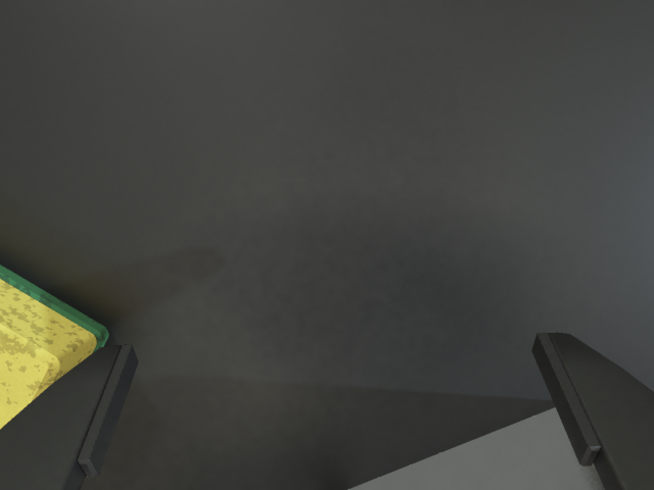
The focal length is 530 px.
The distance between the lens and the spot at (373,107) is 14.5 cm.
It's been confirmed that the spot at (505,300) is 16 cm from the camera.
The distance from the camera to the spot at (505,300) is 16 cm.
